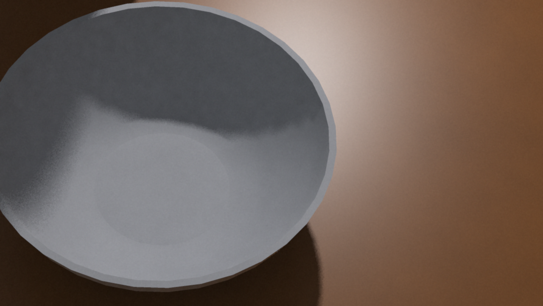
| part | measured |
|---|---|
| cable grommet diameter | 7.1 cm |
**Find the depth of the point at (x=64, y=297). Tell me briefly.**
About 50.3 cm.

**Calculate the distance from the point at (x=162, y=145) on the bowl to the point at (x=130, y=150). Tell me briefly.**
About 1.4 cm apart.

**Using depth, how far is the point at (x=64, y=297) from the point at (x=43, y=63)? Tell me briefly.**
Somewhere around 10.1 cm.

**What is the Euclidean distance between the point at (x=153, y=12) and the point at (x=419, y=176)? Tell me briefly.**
It's about 13.9 cm.

